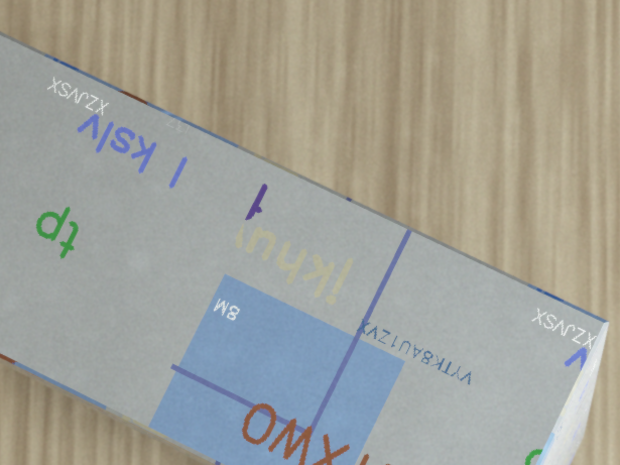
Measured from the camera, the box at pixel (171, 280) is 528 mm away.
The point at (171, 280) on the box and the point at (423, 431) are 61 mm apart.
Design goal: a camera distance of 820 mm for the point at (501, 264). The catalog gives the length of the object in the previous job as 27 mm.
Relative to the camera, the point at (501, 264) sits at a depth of 826 mm.
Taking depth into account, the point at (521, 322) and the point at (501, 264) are 307 mm apart.
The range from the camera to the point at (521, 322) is 520 mm.
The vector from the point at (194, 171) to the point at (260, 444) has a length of 58 mm.
